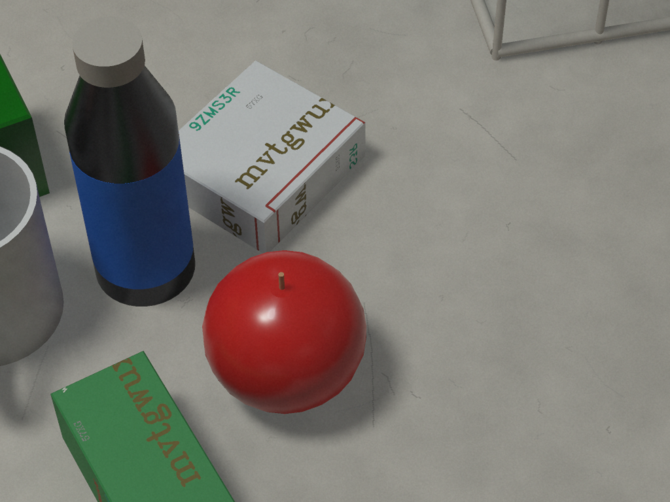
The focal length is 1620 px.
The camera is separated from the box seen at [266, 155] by 83cm.
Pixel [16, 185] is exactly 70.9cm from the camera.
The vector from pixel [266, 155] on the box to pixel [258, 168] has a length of 0.9cm.
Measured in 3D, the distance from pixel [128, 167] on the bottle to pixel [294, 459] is 14.4cm.
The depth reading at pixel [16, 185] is 70.9cm.
